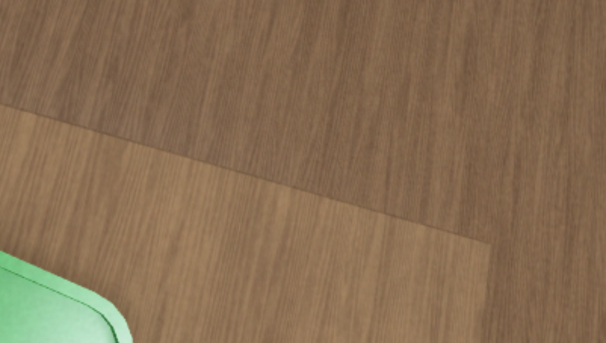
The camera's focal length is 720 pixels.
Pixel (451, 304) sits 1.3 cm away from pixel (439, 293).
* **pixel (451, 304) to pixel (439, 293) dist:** 1.3 cm.
